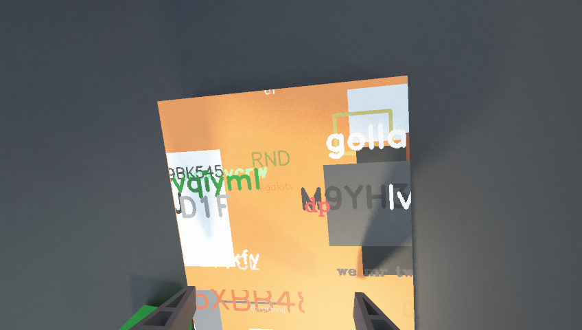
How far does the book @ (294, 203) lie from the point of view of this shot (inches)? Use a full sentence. Measured from the camera, the book @ (294, 203) is 6.9 in away.
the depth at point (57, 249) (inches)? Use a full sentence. Seen from the camera, point (57, 249) lies at a depth of 10.1 in.
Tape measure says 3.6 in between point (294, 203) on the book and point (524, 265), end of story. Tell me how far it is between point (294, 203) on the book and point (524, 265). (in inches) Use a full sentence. The direct distance between point (294, 203) on the book and point (524, 265) works out to 3.6 in.
